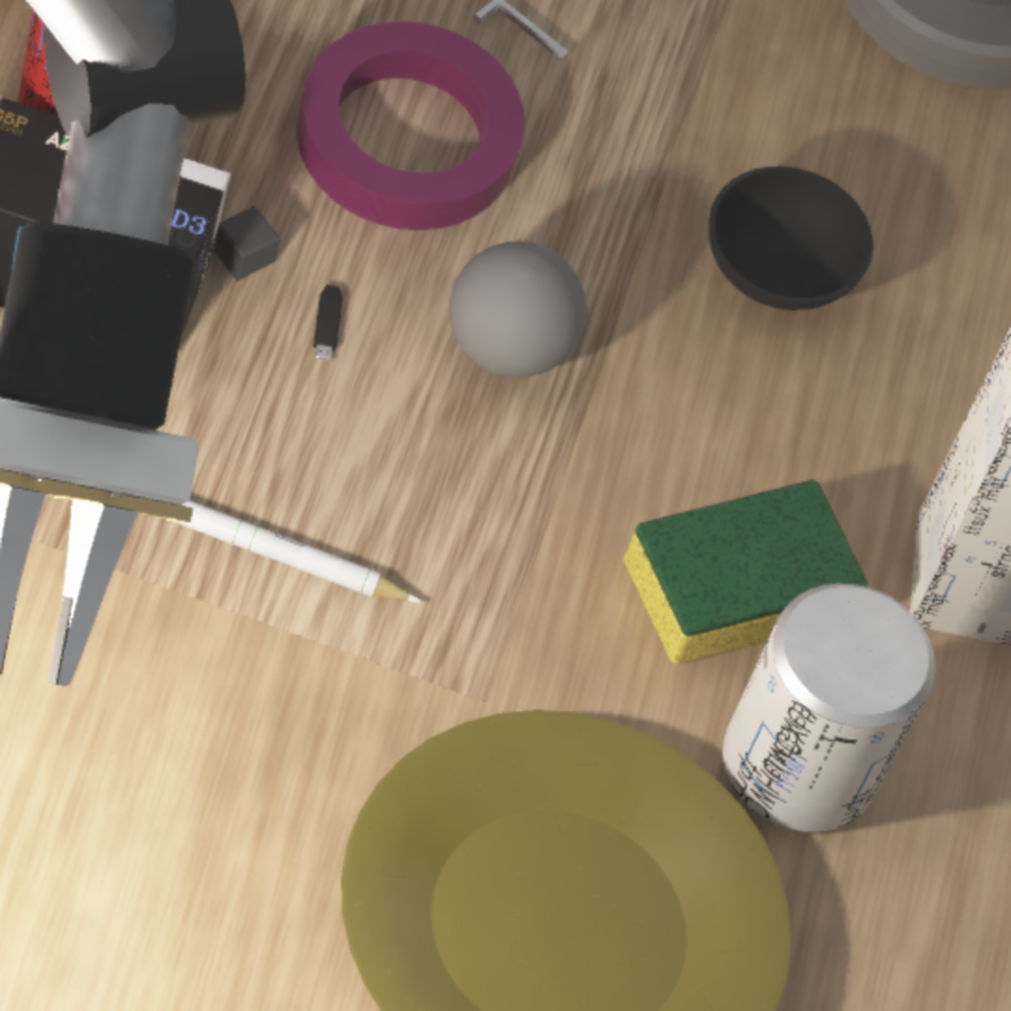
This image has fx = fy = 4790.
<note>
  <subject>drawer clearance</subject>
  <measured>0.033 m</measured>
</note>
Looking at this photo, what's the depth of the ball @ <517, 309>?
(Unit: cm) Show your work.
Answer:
True size ≈ 6.5 cm
Endpoints: (450, 309), (585, 309)
Apparent size = 585 − 450 = 135 px
Depth = focal length × true size / apparent size = 4790 × 6.5 / 135 = 230.6 cm
